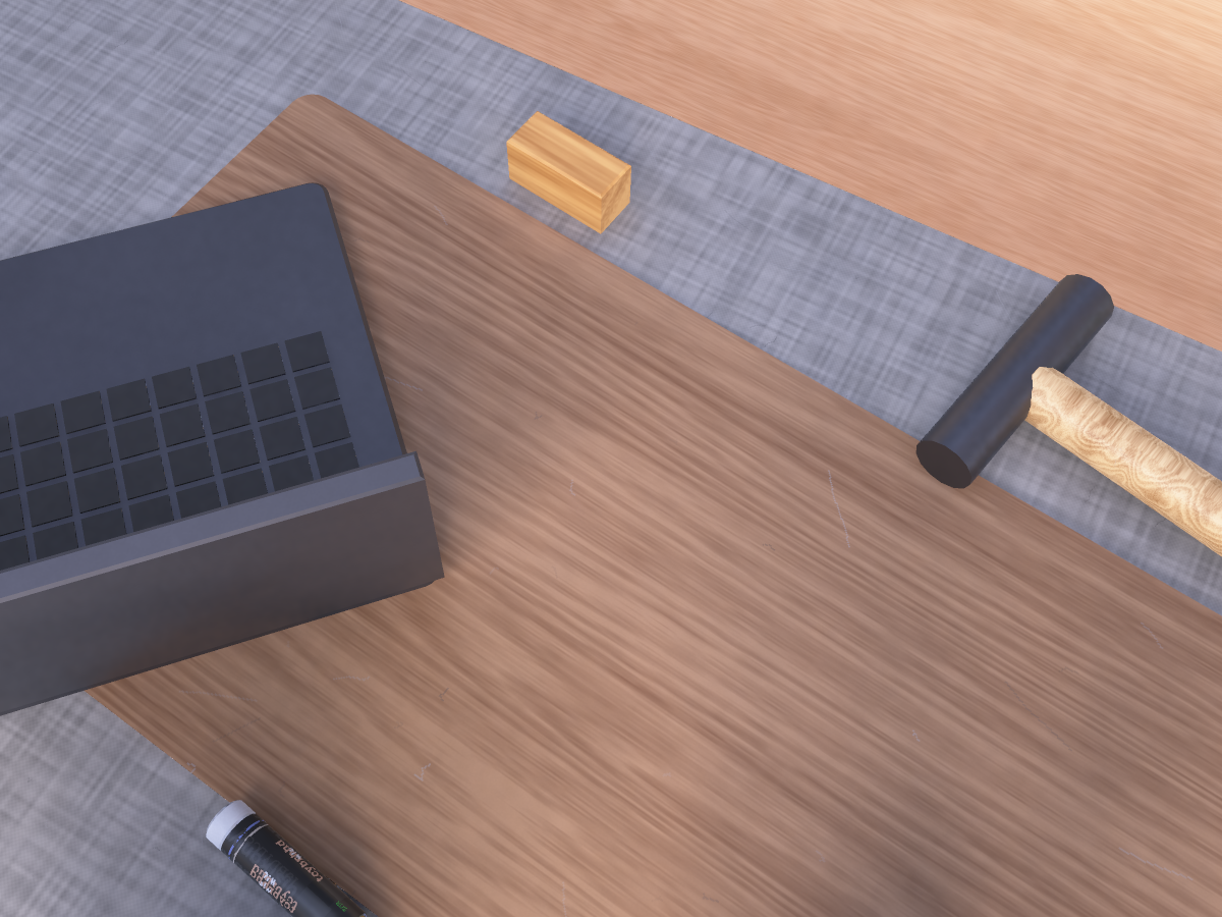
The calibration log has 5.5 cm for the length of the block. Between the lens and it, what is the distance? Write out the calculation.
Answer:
True size ≈ 5.5 cm (from the question)
Edge pixels: (512, 136), (626, 206)
Apparent size = √((626 - 512)² + (206 - 136)²) = 134 px
Focal length ≈ 1320 px
Depth = focal length × true size / apparent size = 1320 × 5.5 / 134 = 54.2 cm
